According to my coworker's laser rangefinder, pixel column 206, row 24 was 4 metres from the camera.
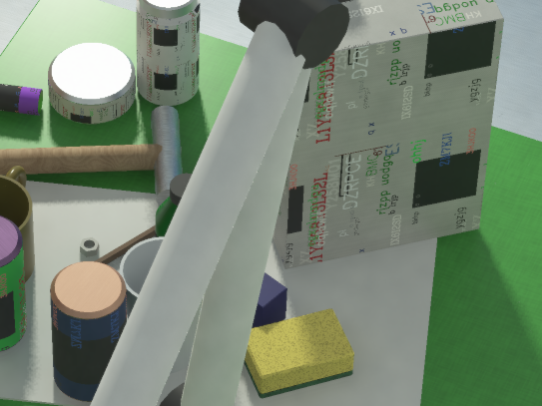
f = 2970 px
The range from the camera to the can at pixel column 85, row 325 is 2.6 metres.
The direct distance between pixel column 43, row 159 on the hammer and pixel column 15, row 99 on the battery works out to 0.1 metres.
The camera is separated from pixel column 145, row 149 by 2.8 metres.
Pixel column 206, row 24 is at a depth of 4 metres.
